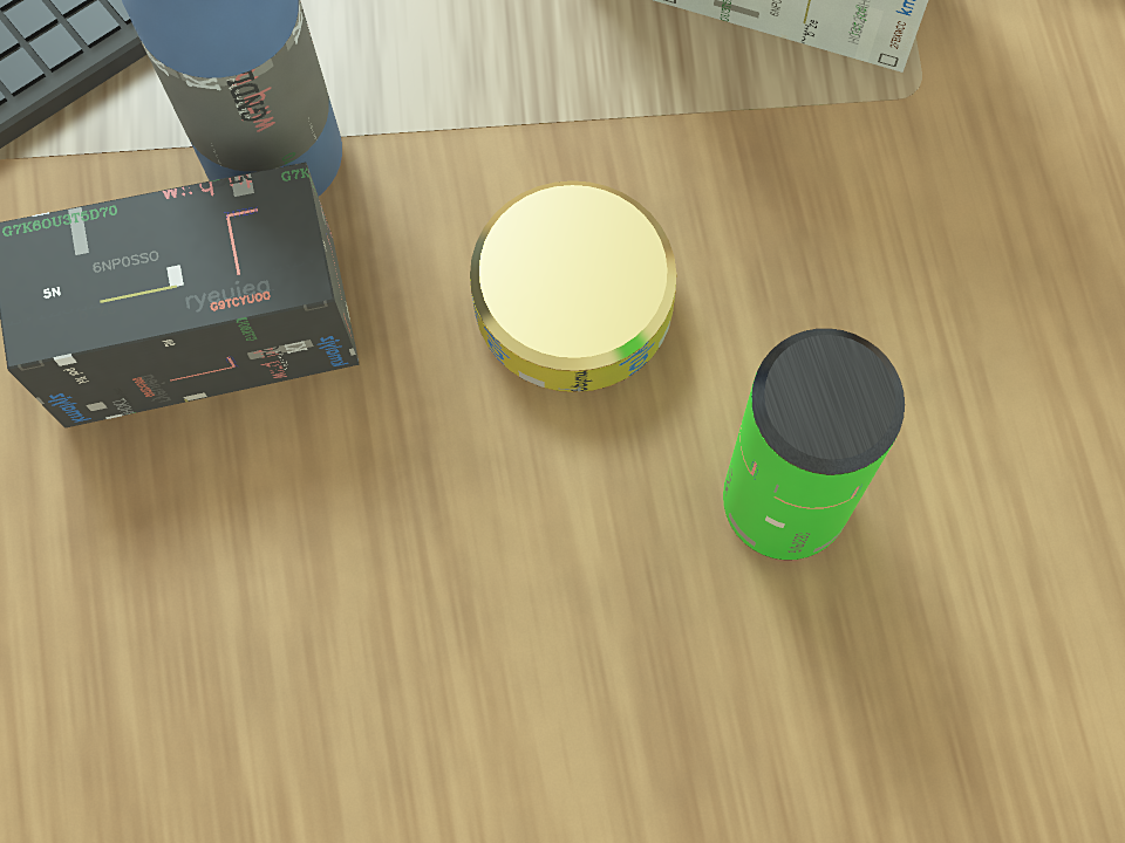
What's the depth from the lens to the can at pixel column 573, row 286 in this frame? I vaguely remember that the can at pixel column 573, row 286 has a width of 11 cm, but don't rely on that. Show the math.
Real span: about 8.3 cm
Edge pixels: (471, 286), (675, 286)
Span in pixels = 675 - 471 = 204 px
Focal length: about 1640 px
Depth = focal length * real span / span in pixels = 1640 * 8.3 / 204 = 66.7 cm
